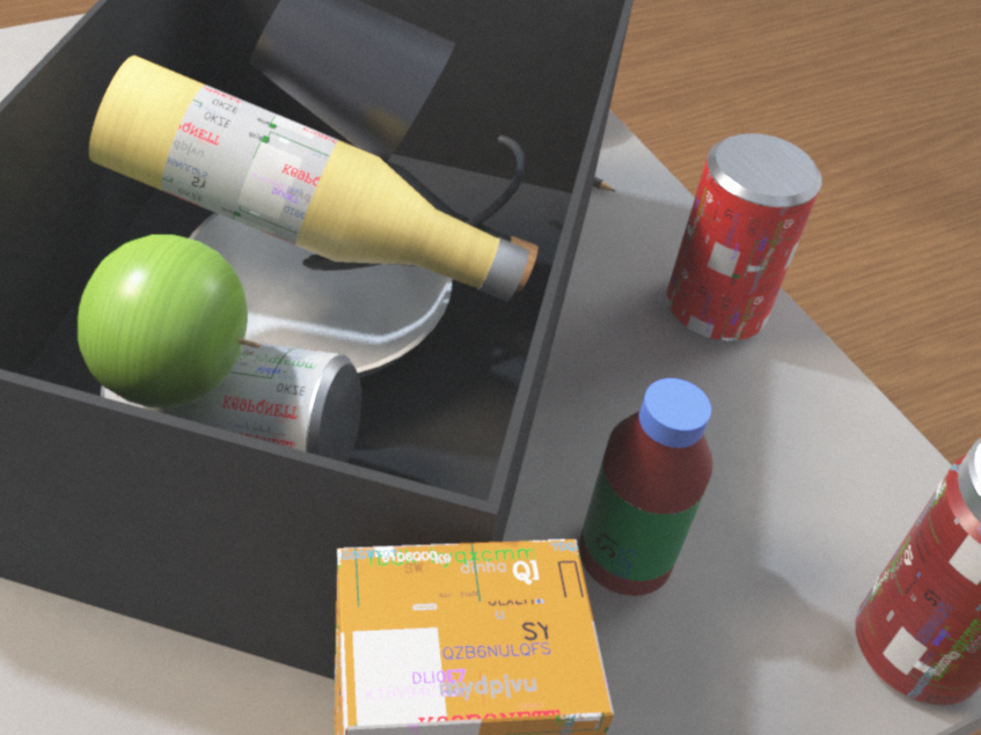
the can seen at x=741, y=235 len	13.1 cm
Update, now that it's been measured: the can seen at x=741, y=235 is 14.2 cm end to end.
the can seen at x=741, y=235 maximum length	14.2 cm
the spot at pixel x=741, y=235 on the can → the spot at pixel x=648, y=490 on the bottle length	21.1 cm
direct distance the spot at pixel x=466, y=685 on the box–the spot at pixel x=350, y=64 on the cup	36.8 cm
